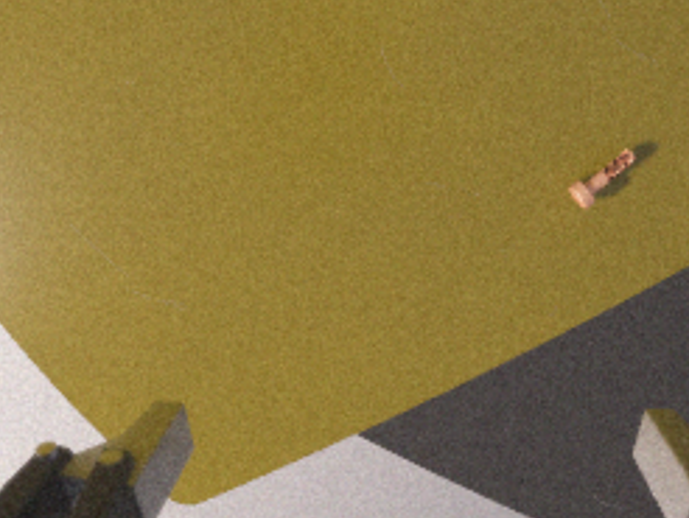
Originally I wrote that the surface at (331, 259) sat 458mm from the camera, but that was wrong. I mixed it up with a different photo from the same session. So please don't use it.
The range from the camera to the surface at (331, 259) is 213mm.
